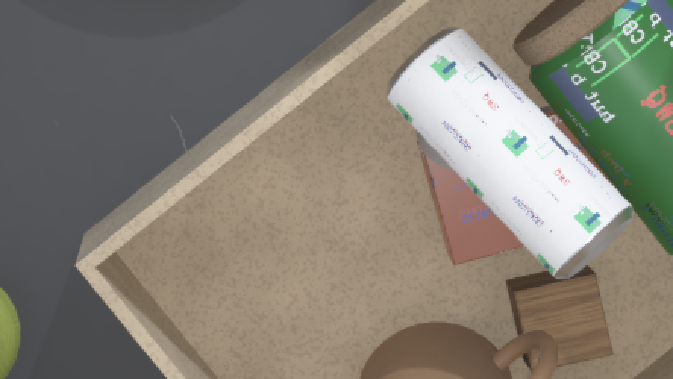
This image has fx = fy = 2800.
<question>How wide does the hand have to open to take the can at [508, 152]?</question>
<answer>0.05 meters</answer>
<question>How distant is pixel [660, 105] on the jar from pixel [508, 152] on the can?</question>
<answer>0.08 meters</answer>
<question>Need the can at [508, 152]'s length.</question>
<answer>0.14 meters</answer>
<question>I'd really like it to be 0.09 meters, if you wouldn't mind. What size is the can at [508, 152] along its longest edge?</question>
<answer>0.14 meters</answer>
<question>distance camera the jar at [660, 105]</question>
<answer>1.42 meters</answer>
